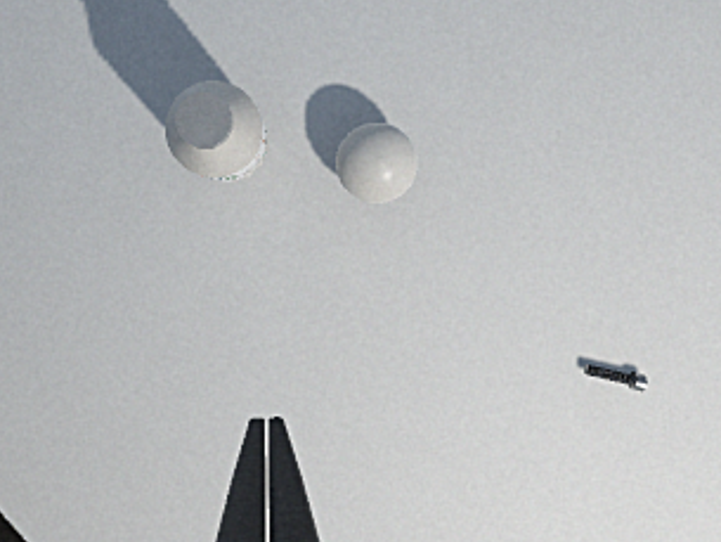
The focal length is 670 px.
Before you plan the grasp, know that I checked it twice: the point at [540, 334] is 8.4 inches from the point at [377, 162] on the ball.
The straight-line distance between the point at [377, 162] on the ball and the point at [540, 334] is 8.4 inches.
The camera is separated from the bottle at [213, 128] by 15.6 inches.
